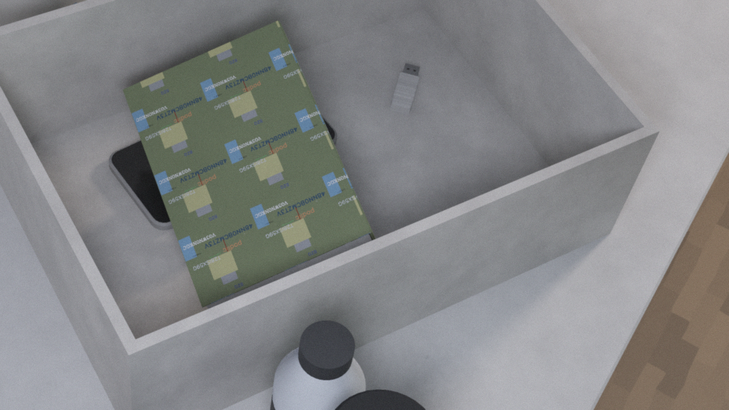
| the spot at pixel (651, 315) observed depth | 187 centimeters |
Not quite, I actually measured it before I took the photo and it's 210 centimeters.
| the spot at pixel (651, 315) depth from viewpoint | 210 centimeters |
